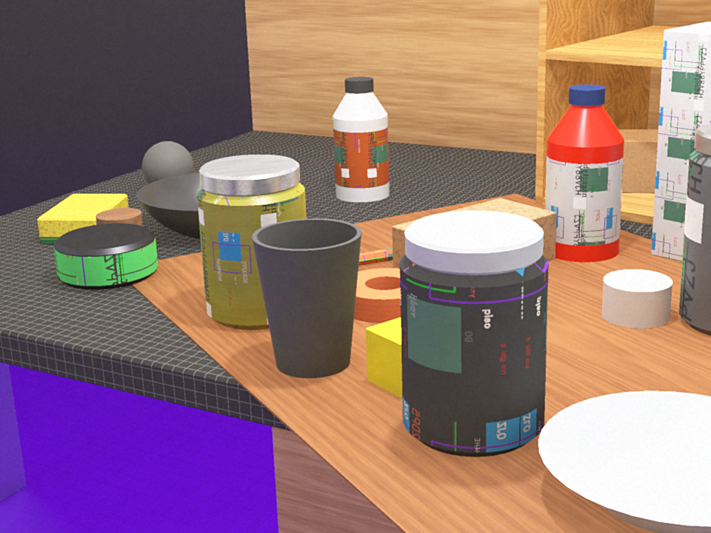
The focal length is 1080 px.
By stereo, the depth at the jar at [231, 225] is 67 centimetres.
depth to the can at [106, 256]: 77 centimetres
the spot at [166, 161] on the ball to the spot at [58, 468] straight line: 129.7 centimetres
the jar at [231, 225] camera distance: 67 centimetres
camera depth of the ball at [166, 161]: 101.7 centimetres
